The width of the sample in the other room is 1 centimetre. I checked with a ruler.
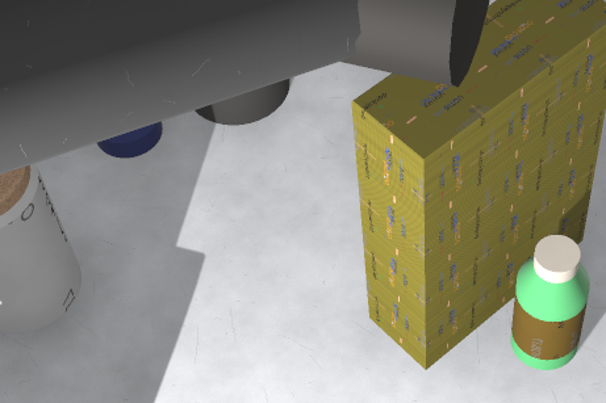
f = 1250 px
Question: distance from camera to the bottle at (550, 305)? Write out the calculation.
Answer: Physical size ~ 4.8 cm
Edge pixels: (514, 298), (584, 306)
Size in pixels = sqrt((584 - 514)**2 + (306 - 298)**2) = 70 px
Distance from the camera = focal length * physical size / size in pixels = 1250 * 4.8 / 70 = 85.7 cm
